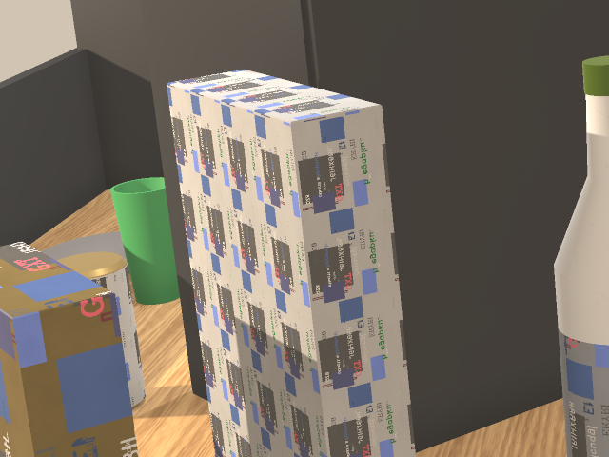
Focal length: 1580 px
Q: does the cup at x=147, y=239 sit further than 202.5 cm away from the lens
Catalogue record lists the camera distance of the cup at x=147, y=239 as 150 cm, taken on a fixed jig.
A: no
